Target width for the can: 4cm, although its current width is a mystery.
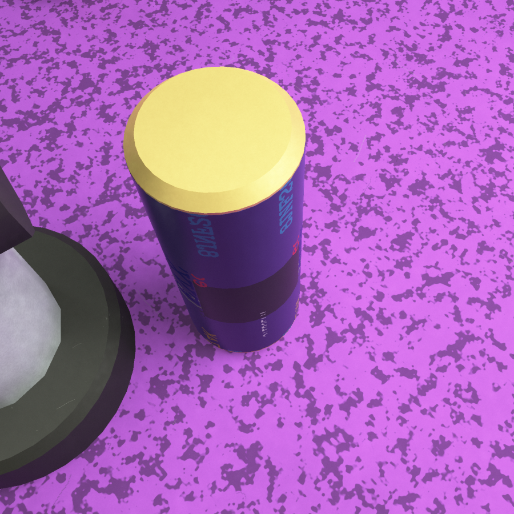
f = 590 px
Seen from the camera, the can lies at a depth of 15.9cm.
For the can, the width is 5.1cm.
